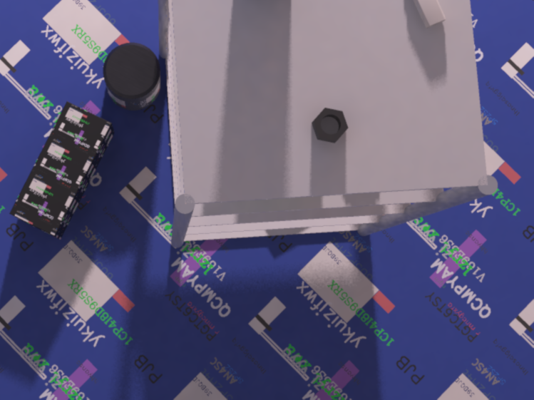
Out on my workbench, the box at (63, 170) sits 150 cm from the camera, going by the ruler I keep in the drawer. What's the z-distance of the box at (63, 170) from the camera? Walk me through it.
Depth ≈ 150.0 cm (your figure)
Answer: 150.0 cm
